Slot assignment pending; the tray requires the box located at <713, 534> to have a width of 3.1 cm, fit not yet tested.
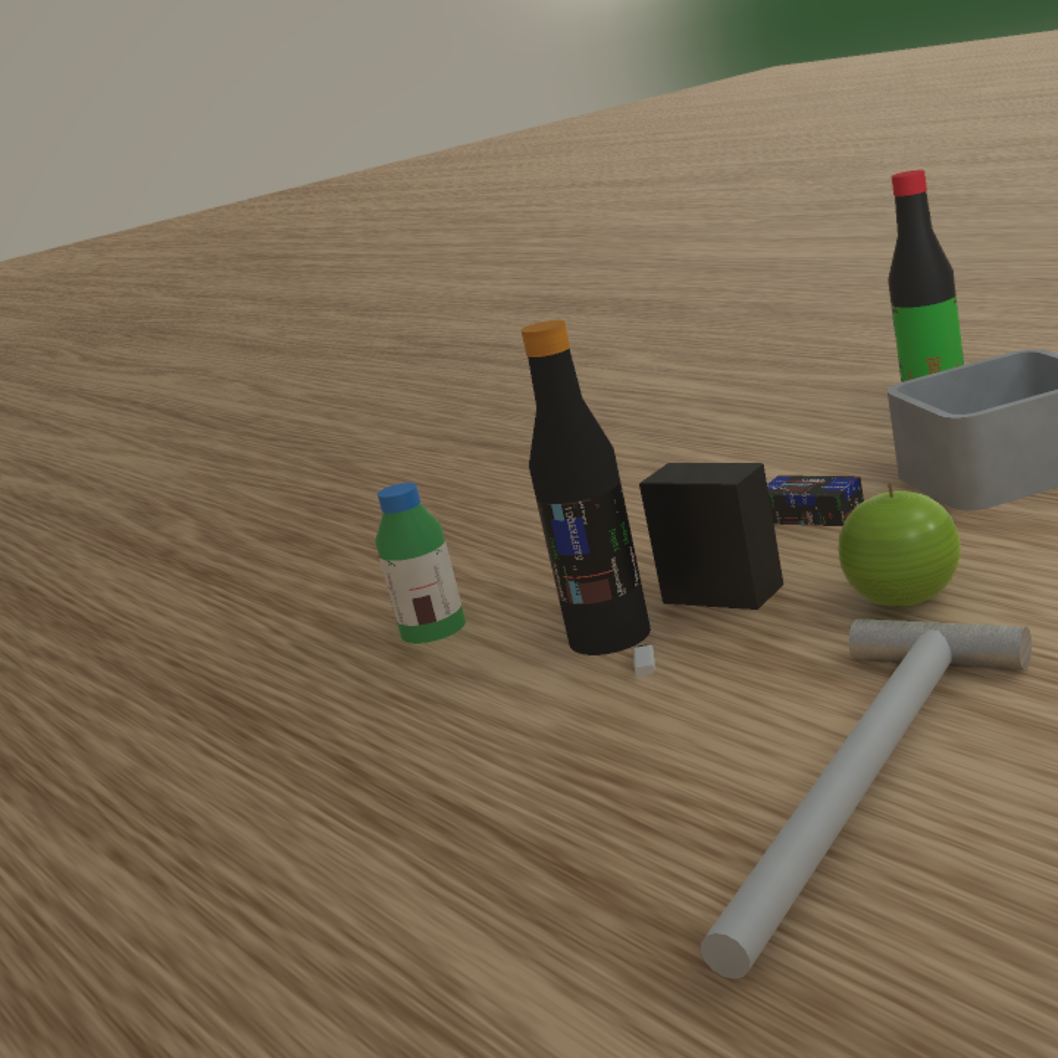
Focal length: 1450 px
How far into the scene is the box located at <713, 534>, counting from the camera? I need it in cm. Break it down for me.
True size ≈ 9.2 cm
Opposite edges: (651, 546), (774, 526)
Size in pixels = √((774 - 651)² + (546 - 526)²) = 125 px
Depth = focal length × true size / size in pixels = 1450 × 9.2 / 125 = 106.7 cm
